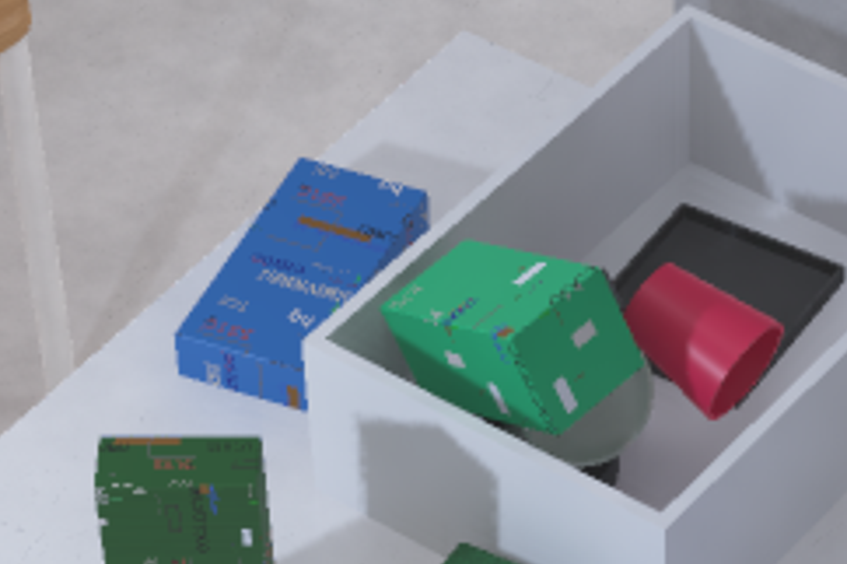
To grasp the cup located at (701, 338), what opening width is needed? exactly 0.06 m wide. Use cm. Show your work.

Physical size = 6.0 cm (from the question)
So the width is 6.0 cm.
